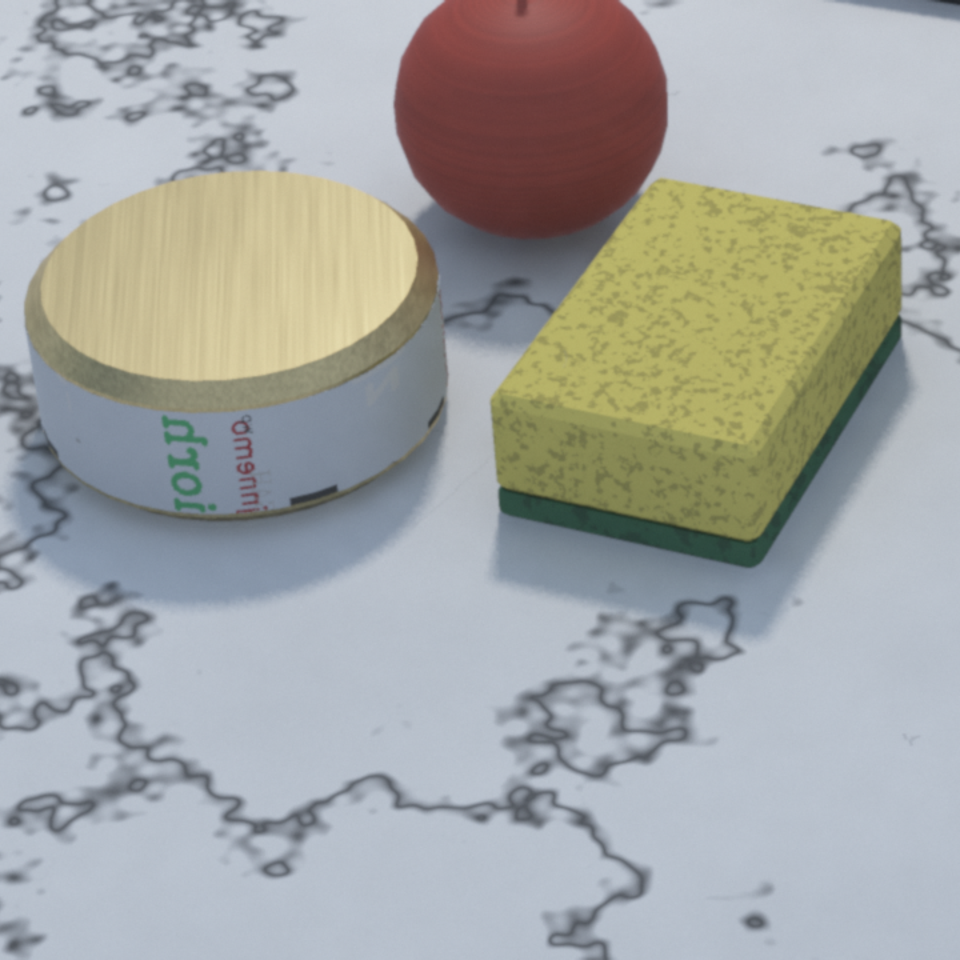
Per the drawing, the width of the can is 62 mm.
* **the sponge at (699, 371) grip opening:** 46 mm
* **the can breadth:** 62 mm
